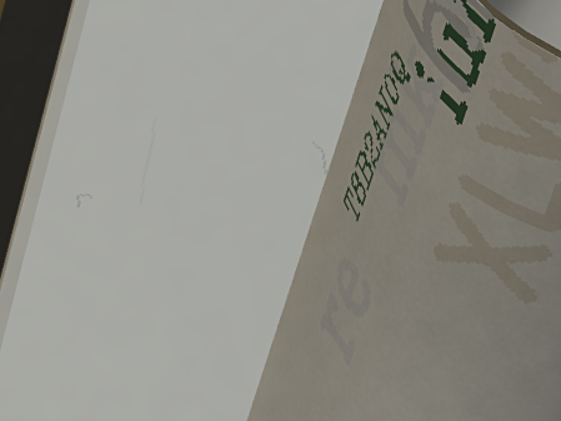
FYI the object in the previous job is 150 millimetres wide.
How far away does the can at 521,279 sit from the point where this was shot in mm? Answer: 708 millimetres.
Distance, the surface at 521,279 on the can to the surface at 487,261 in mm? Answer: 4 millimetres.
